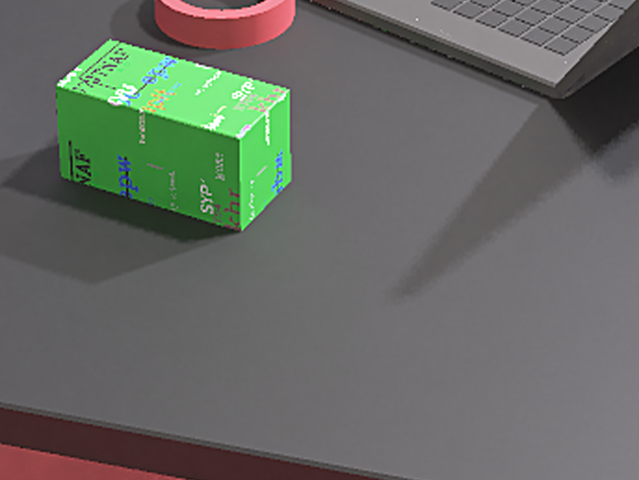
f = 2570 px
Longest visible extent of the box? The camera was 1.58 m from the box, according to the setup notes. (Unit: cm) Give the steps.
Distance from the camera ~ 158.0 cm (as stated)
Edge pixels: (56, 101), (288, 167)
Span in the image = sqrt((288 - 56)**2 + (167 - 101)**2) = 241 px
True span = distance from the camera * span in the image / focal length = 158.0 * 241 / 2570 = 14.8 cm
